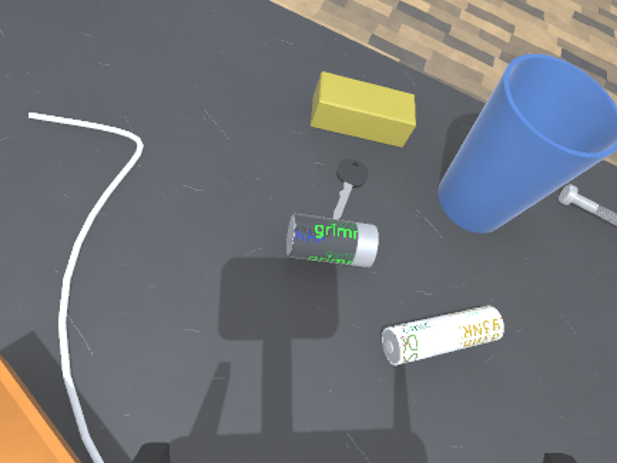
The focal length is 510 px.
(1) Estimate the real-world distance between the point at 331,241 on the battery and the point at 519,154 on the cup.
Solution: 0.113 meters.
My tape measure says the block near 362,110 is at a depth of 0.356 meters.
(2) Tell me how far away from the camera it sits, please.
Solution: 0.356 meters.
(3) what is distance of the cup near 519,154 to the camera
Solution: 0.284 meters.
